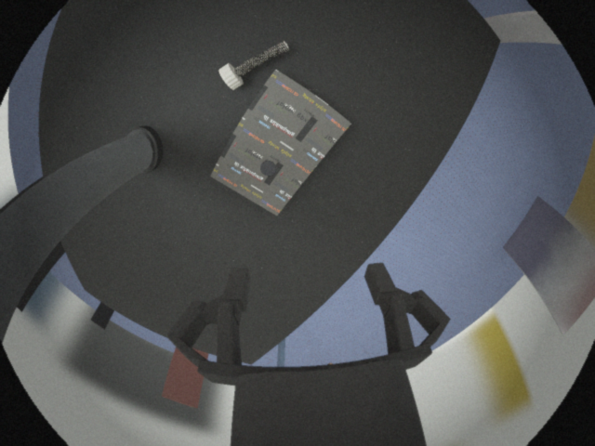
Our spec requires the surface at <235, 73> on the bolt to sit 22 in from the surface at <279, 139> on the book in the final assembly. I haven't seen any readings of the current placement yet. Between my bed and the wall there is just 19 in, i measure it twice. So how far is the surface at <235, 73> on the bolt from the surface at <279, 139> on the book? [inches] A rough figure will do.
5 in
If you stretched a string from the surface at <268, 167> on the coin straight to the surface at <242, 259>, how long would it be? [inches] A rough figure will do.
9 in
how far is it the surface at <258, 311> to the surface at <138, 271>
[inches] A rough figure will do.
16 in
